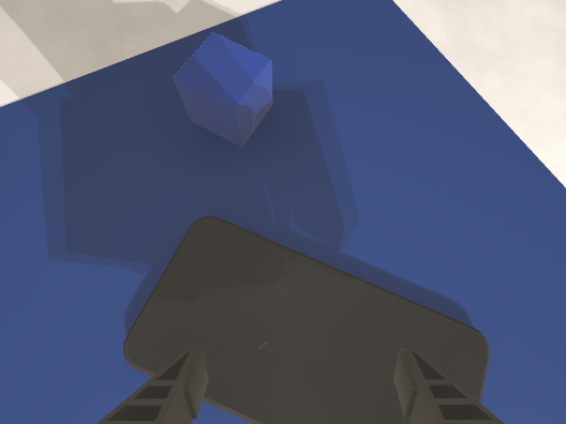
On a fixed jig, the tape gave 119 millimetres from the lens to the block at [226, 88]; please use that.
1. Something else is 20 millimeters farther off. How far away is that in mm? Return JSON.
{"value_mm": 139}
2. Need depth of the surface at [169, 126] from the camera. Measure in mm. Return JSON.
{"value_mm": 144}
